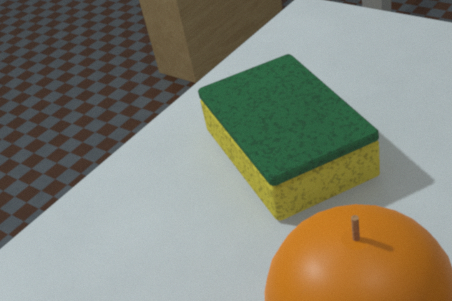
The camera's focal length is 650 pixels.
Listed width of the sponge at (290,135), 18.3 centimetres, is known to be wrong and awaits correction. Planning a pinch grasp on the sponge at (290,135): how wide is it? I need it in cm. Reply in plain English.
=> The width across the sponge at (290,135) works out to 7 centimetres.
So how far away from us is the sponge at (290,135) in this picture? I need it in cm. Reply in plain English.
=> The camera sees the sponge at (290,135) at a depth of 32.9 centimetres.
